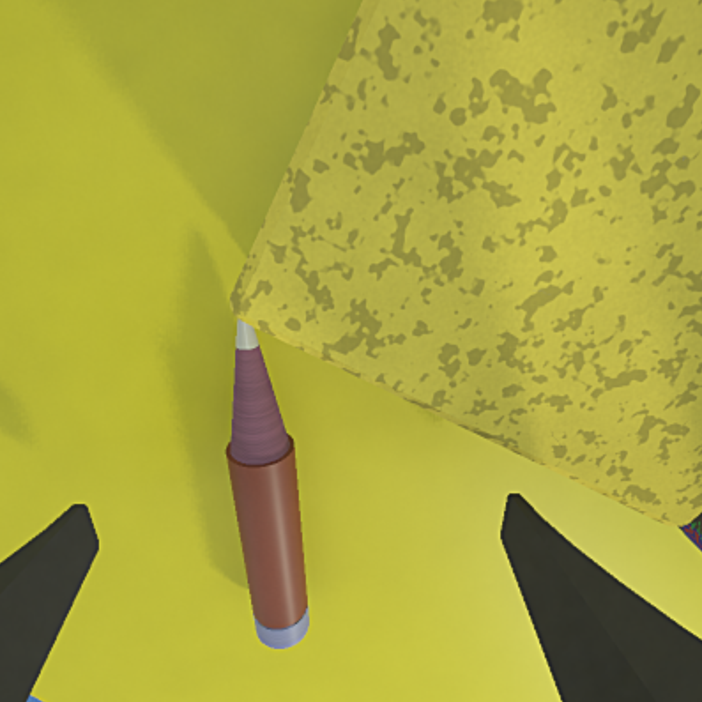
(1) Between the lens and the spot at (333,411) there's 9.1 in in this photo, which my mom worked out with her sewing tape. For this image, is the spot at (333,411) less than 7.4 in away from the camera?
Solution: no
